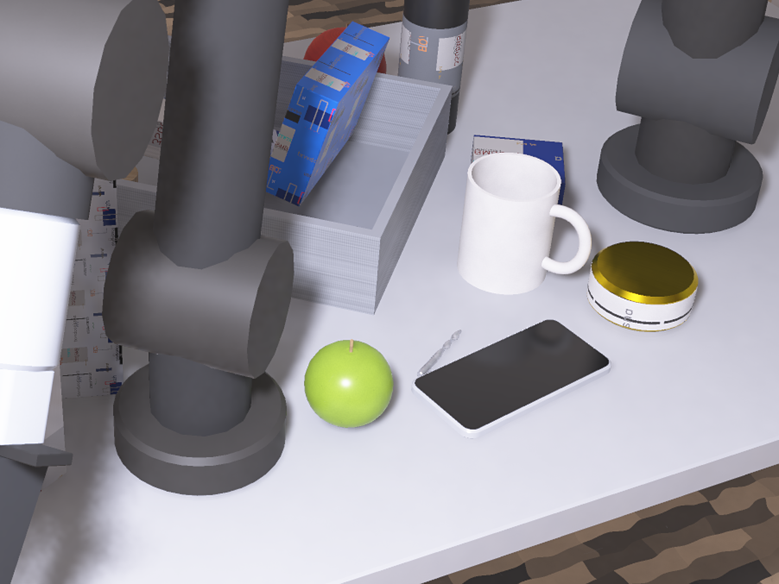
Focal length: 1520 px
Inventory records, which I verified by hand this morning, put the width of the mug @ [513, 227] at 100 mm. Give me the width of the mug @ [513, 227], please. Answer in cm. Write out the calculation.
Physical size = 10.0 cm (from the question)
No estimate is needed, so the answer is 10.0 cm.
